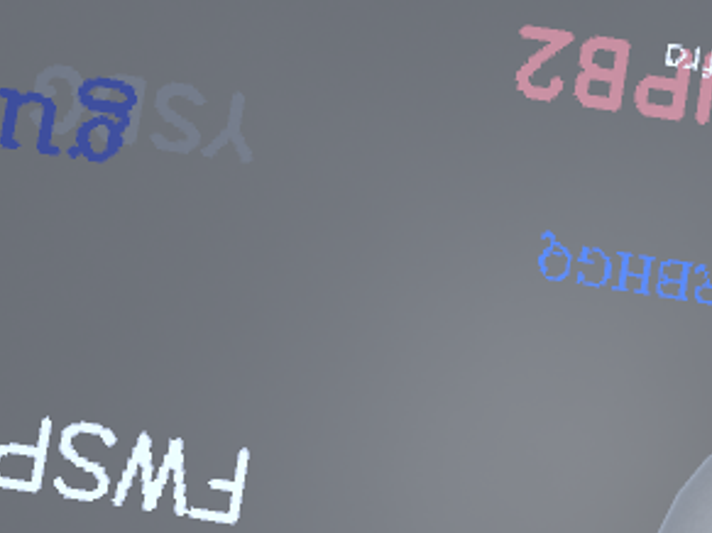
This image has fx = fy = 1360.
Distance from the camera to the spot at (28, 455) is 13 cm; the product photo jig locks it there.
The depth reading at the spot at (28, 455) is 13 cm.
